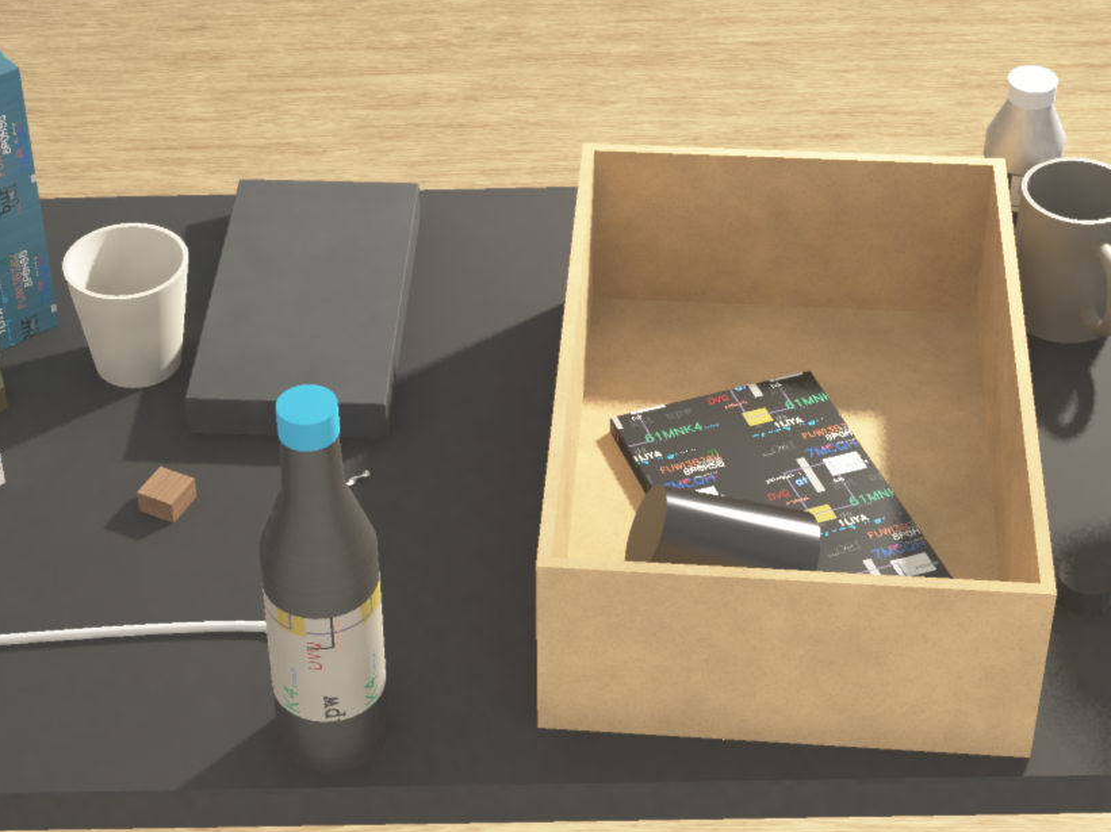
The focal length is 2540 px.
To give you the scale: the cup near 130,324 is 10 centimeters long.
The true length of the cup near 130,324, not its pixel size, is 10 centimeters.
